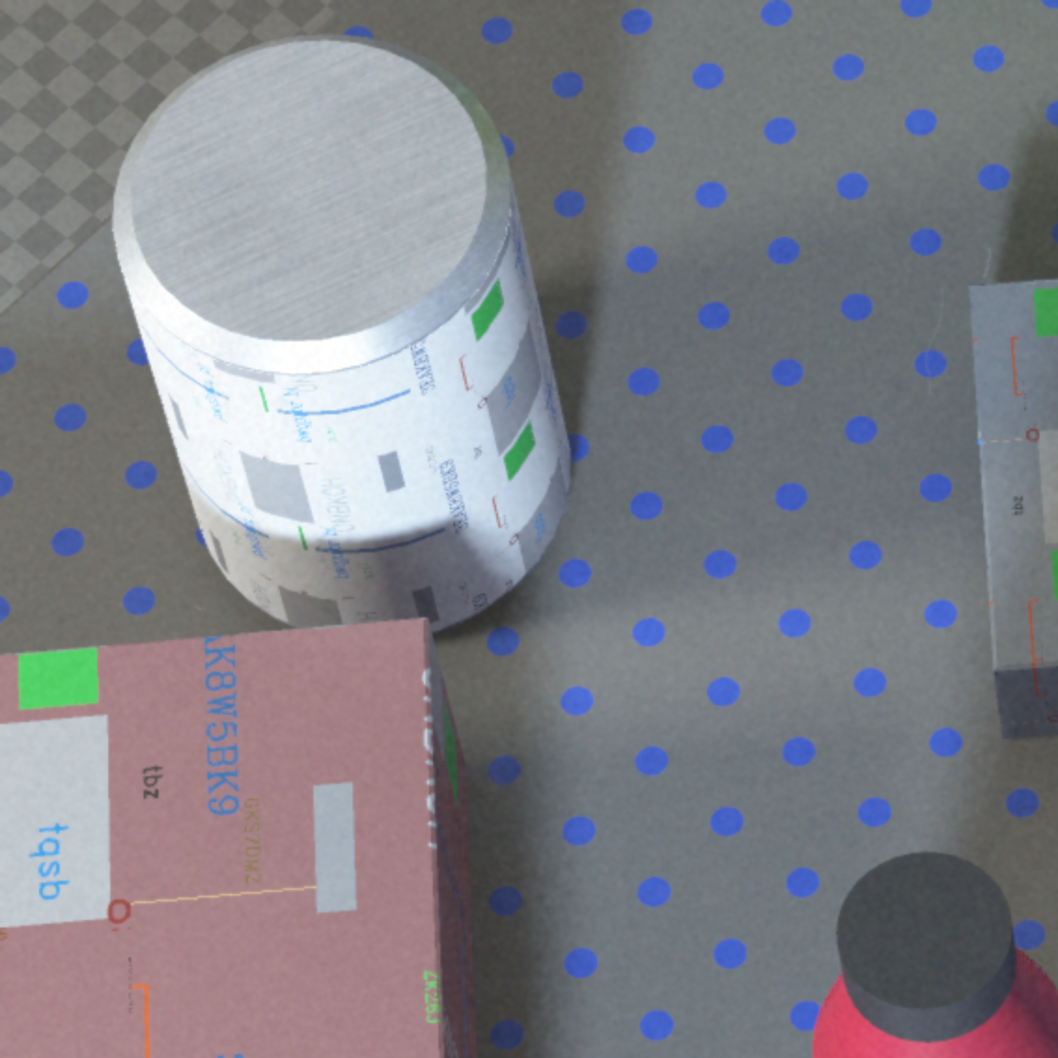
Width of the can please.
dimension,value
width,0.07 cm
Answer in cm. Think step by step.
0.07 cm can't be right, so I'll go by the picture.
Depth ≈ 145.6 cm
Edges: (156, 379), (537, 296)
Size in pixels = sqrt((537 - 156)^2 + (379 - 296)^2) = 390 px
Focal length ≈ 7780 px
True size = depth * size in pixels / focal length = 145.6 * 390 / 7780 = 7.3 cm
